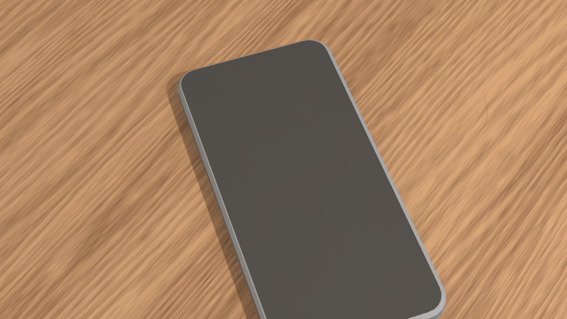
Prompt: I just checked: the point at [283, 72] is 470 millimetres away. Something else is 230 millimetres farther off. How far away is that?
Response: 700 millimetres

